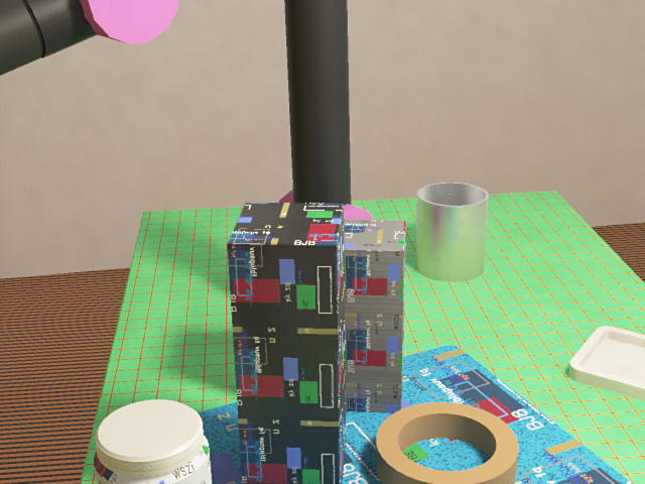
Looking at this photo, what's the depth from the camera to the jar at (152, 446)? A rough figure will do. 0.58 metres
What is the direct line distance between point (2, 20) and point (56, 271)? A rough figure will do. 2.51 metres
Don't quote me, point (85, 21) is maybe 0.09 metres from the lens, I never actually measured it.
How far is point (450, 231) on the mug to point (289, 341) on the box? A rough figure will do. 0.42 metres
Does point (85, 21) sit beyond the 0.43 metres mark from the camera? yes
